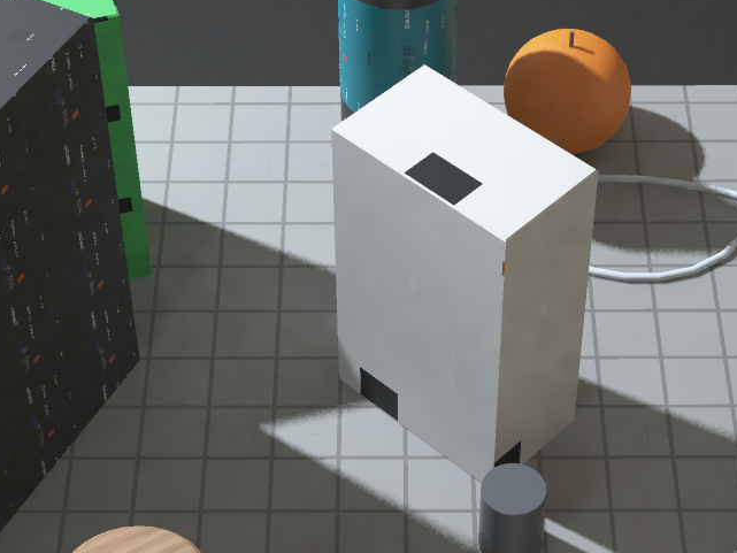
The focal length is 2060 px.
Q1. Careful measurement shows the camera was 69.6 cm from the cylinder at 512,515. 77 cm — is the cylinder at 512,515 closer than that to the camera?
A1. Yes.

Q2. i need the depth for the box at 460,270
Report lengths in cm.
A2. 67.8

